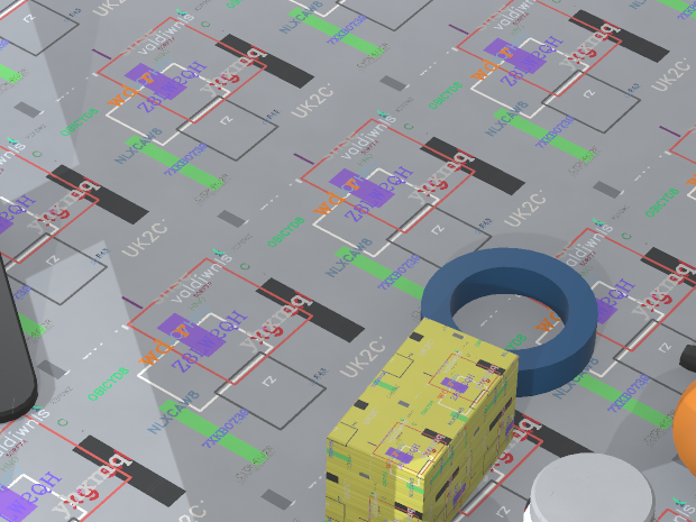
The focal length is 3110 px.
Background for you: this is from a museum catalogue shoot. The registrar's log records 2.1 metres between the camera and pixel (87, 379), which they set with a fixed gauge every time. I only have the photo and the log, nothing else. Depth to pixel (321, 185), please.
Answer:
~2.25 metres
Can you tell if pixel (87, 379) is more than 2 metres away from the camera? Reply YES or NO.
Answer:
YES
